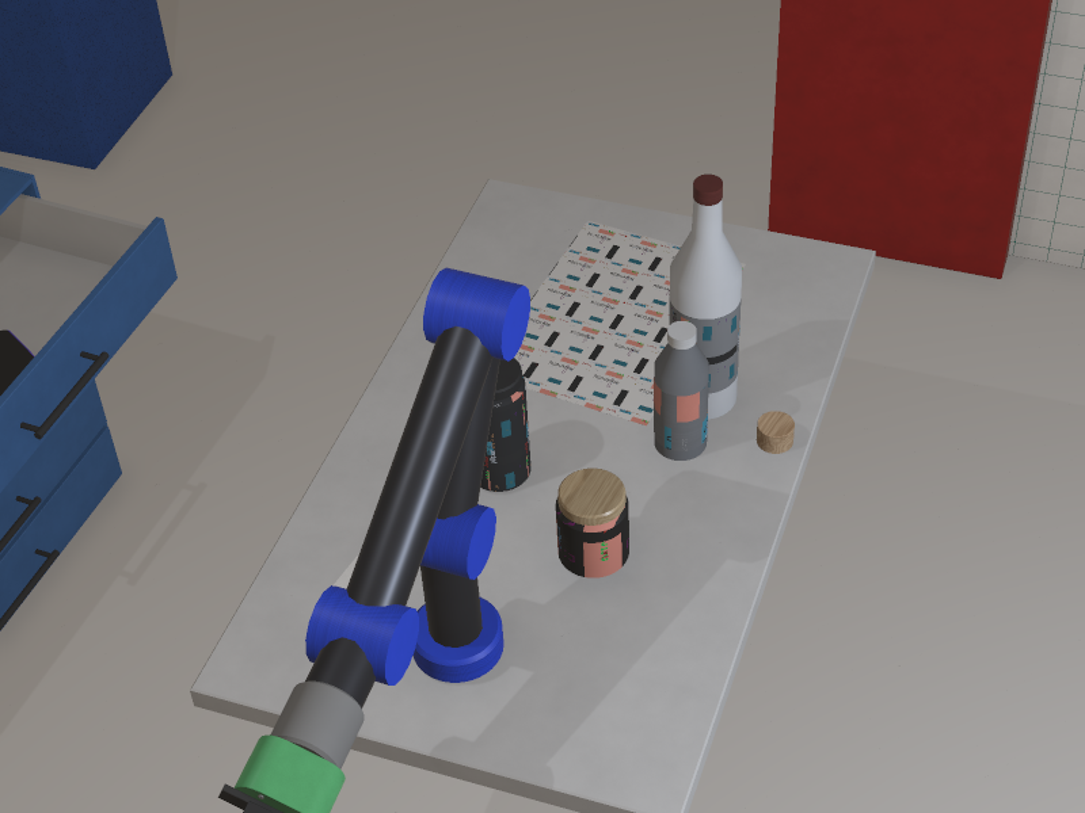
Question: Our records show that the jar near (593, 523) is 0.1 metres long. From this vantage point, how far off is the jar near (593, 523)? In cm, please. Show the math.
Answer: Actual size ≈ 10.0 cm (from the question)
Edges: (592, 469), (592, 577)
Size in pixels = 577 − 469 = 108 px
Focal length ≈ 1880 px
Depth = focal length × actual size ÷ size in pixels = 1880 × 10.0 ÷ 108 = 174.1 cm
